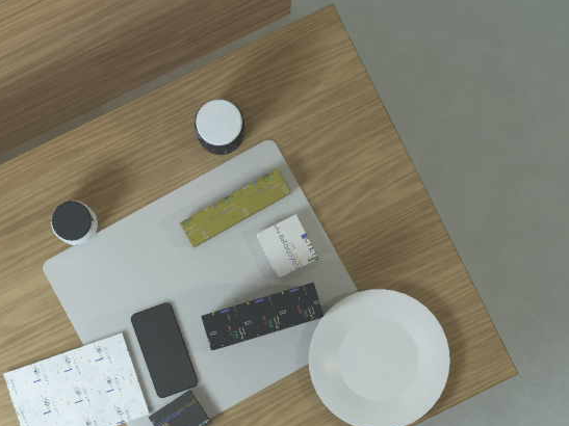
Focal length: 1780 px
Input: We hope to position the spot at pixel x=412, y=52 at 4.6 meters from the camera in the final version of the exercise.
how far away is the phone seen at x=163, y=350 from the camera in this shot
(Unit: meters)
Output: Approximately 3.1 meters.
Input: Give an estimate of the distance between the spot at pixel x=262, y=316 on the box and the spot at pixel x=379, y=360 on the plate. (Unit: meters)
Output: Approximately 0.3 meters.
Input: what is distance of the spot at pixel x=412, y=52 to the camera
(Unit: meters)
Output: Approximately 4.1 meters.
